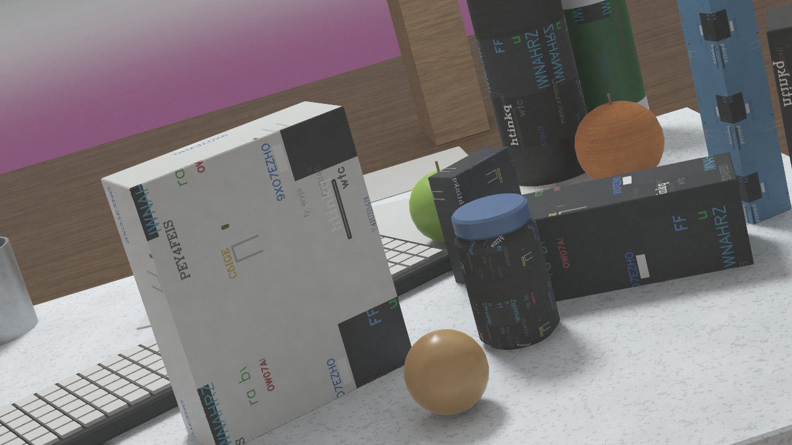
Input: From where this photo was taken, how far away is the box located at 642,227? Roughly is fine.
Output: About 103 cm from the camera.
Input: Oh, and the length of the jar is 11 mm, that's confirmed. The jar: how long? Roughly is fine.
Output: Roughly 11 cm. The 11 mm figure must have the wrong number or unit.
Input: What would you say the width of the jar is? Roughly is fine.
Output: It's about 6 cm across.
